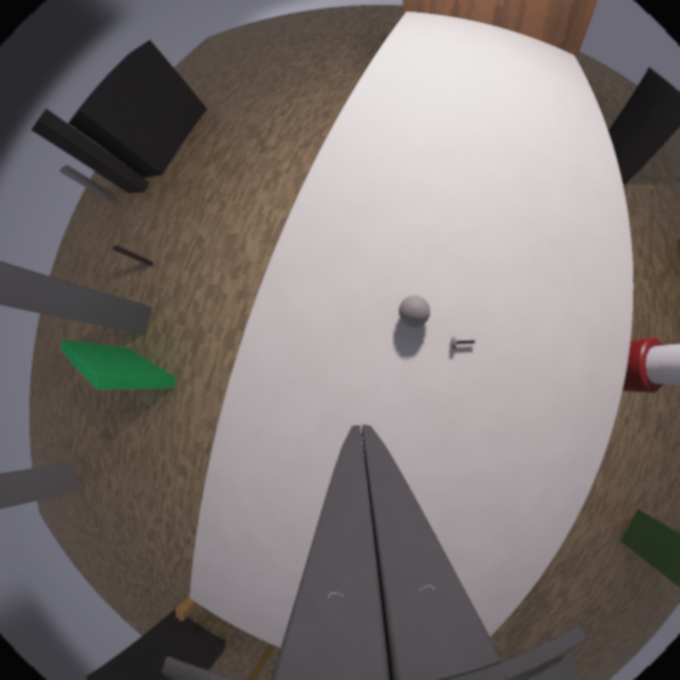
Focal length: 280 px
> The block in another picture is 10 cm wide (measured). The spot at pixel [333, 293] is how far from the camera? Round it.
Depth: 37 cm.
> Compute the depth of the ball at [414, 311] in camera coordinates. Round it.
Maybe 31 cm.
